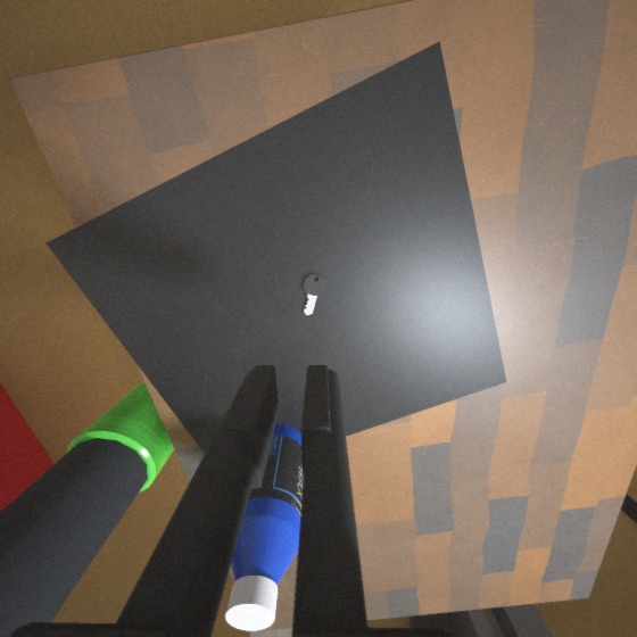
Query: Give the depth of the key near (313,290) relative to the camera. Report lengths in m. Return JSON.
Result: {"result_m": 0.216}
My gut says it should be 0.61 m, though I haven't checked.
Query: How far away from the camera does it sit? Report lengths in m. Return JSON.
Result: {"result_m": 0.216}
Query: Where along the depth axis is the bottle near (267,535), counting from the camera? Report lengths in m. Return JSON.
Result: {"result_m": 0.174}
